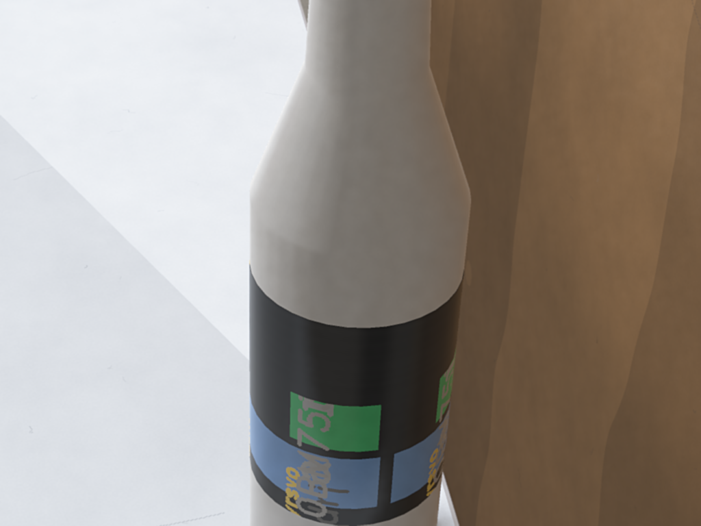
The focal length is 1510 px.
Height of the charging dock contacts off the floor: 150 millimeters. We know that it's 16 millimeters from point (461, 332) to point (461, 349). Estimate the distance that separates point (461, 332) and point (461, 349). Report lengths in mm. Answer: 16
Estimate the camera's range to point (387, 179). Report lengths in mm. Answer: 492
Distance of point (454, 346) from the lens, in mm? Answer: 557
